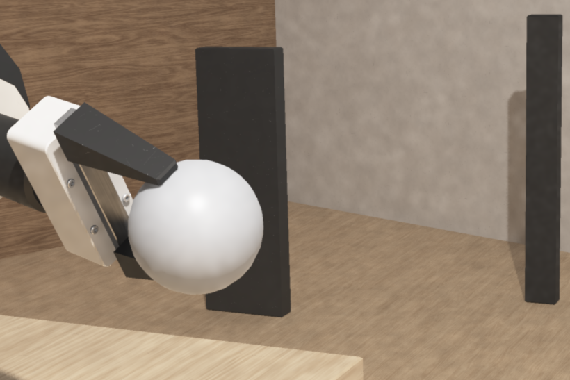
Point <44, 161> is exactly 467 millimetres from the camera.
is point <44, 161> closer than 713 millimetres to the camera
Yes
